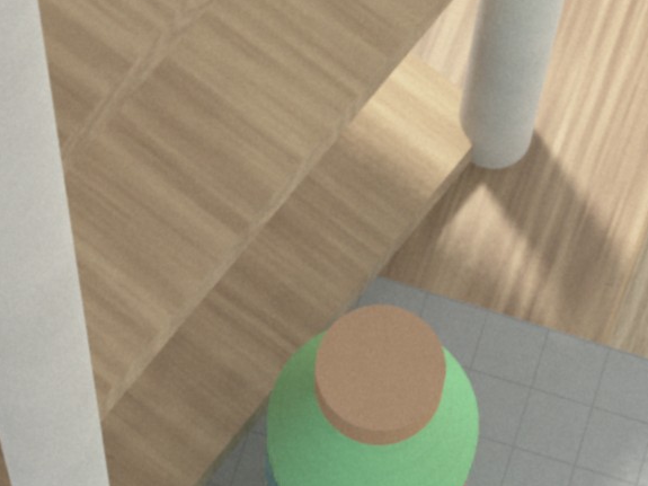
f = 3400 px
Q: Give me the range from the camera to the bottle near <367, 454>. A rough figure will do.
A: Around 79 cm.
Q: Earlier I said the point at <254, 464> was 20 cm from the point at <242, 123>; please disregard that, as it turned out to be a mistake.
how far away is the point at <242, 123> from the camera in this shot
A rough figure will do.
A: 77 cm or so.
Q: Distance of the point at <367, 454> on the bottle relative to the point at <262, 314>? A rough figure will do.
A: The distance is about 14 cm.
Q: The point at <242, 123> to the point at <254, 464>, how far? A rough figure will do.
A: It's about 18 cm.
